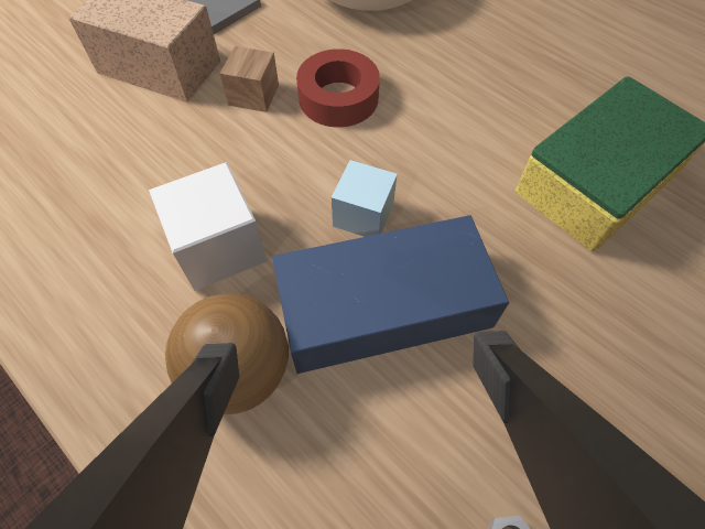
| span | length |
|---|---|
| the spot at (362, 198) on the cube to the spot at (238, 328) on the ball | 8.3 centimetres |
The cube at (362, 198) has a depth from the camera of 22.3 centimetres.
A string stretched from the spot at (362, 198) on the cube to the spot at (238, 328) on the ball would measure 8.3 centimetres.
